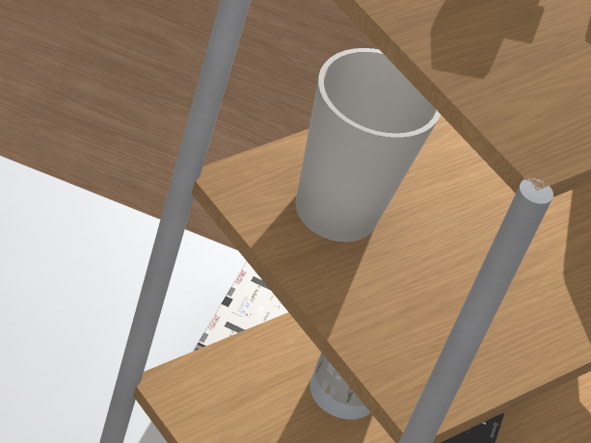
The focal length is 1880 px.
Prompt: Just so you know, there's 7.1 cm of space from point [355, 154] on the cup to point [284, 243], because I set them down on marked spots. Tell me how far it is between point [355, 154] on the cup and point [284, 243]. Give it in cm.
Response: 7.1 cm

